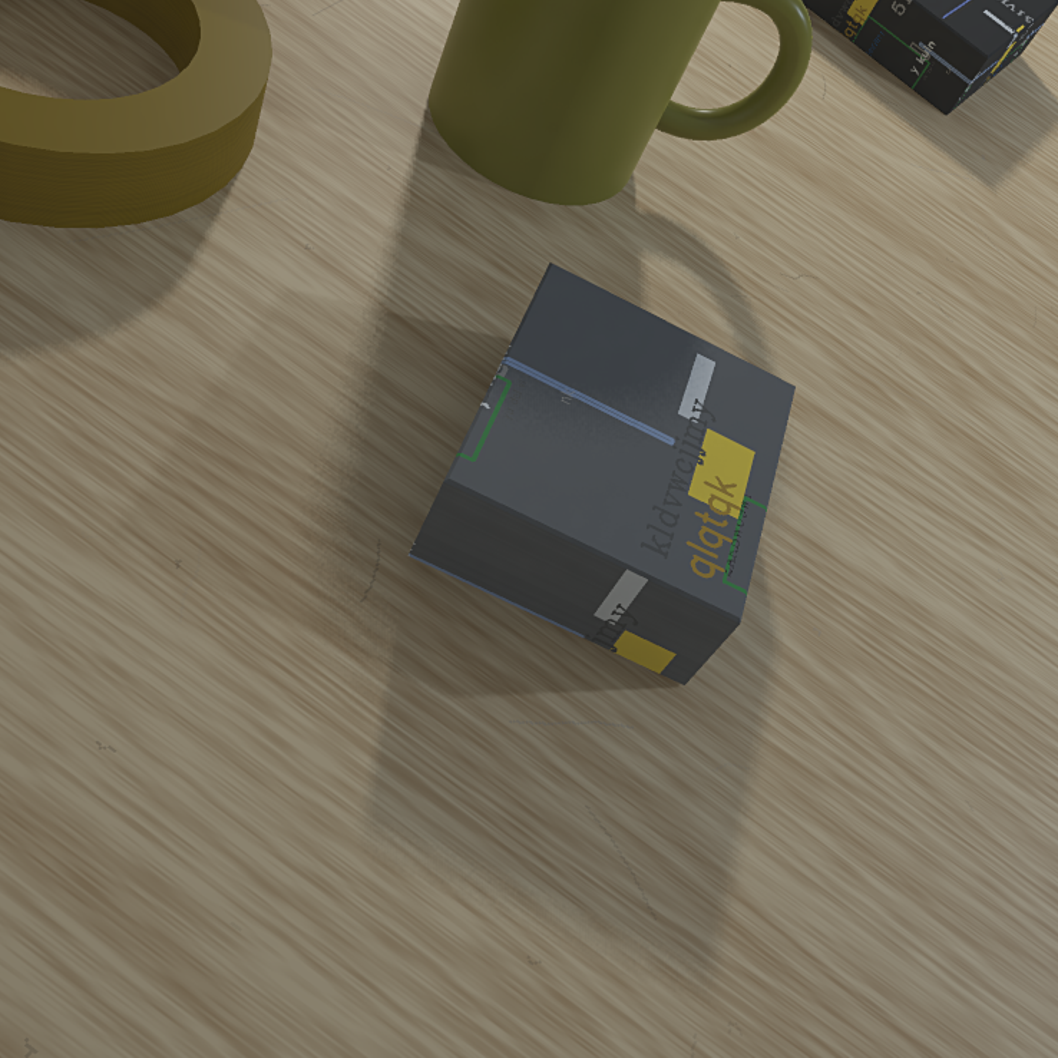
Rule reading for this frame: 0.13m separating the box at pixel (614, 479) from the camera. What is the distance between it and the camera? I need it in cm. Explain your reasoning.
Depth = 13.0 cm (as stated)
So the depth is 13.0 cm.
